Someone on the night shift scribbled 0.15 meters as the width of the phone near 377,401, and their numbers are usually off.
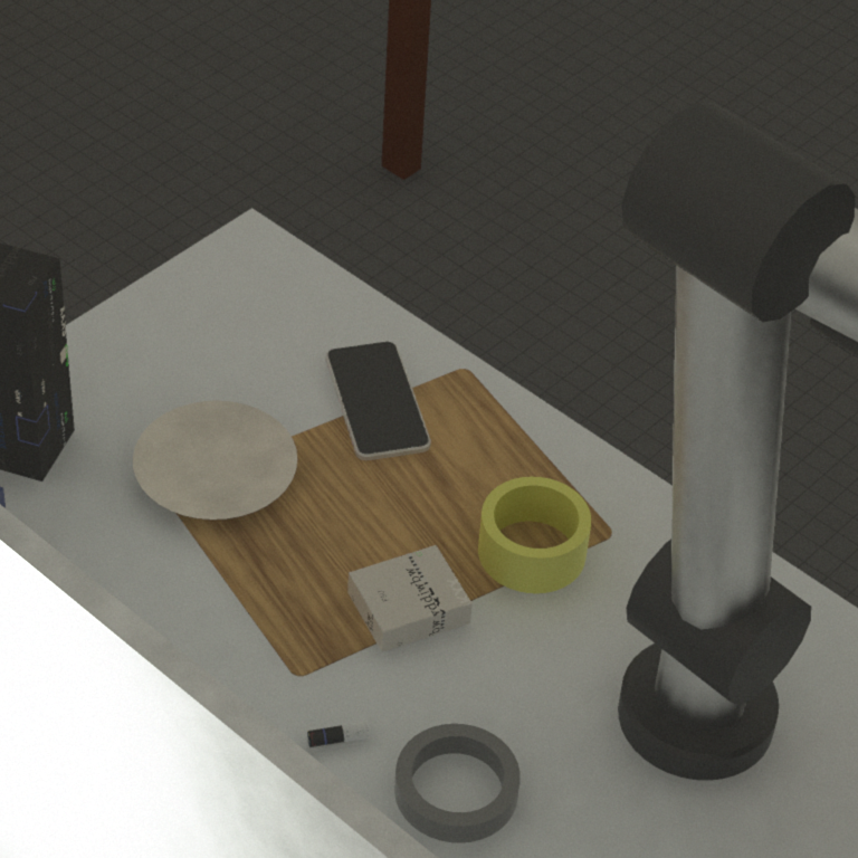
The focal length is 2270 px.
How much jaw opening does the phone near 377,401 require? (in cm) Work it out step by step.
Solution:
Depth ≈ 216.7 cm
Endpoints: (342, 412), (411, 389)
Size in pixels = sqrt((411 - 342)^2 + (412 - 389)^2) = 73 px
Real size = depth * size in pixels / focal length = 216.7 * 73 / 2270 = 7.0 cm
